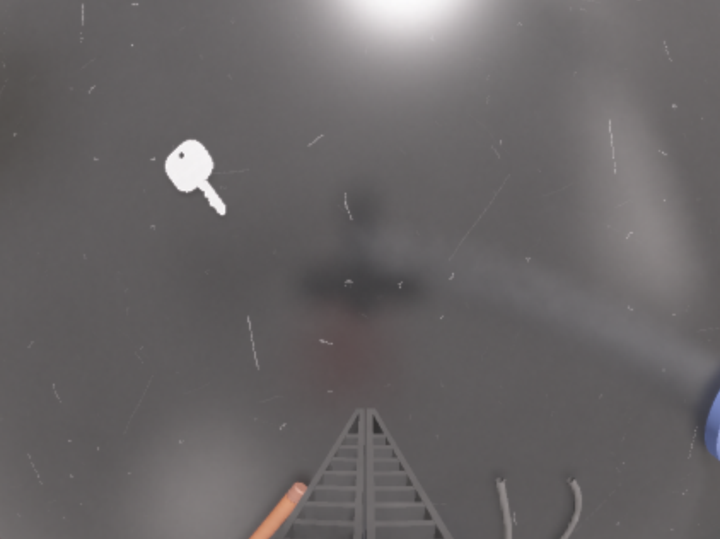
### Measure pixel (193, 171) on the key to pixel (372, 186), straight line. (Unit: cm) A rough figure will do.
10cm

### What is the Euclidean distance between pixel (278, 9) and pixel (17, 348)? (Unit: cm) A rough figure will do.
29cm

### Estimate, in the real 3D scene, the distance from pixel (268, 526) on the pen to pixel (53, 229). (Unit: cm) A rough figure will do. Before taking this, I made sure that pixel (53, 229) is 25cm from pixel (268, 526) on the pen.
25cm

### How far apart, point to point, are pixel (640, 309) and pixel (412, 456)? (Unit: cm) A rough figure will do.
18cm

